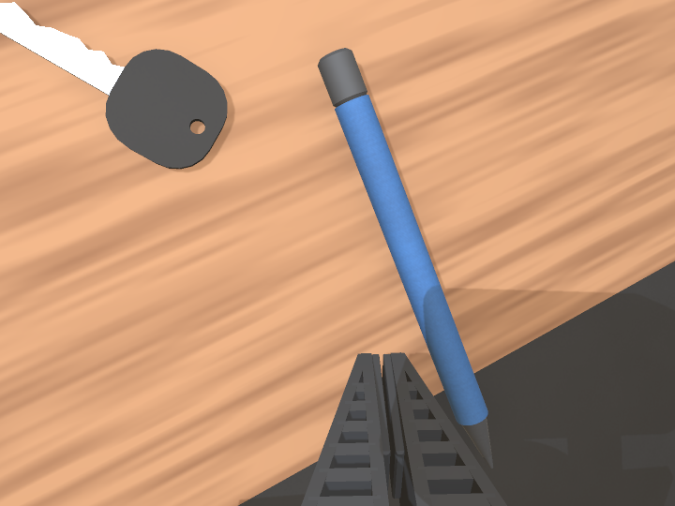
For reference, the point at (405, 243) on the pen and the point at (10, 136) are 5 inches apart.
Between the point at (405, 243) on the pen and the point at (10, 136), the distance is 5 inches.
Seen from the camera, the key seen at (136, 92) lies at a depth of 6 inches.
